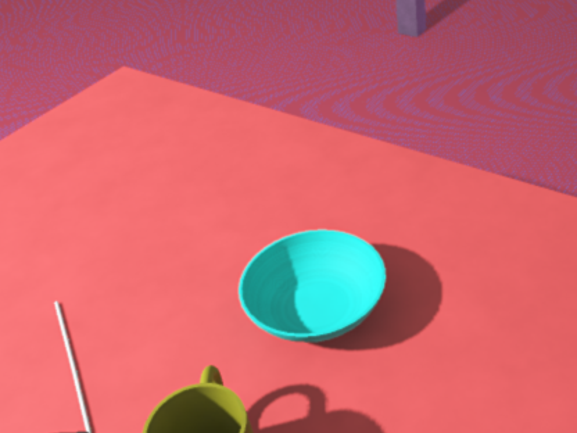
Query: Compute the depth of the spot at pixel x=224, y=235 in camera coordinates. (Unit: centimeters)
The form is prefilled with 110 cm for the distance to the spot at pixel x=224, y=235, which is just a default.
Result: 80.4
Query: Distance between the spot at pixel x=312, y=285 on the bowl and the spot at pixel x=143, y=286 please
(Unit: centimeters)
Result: 18.5
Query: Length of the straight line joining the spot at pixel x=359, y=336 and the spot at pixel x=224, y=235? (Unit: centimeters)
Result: 22.4
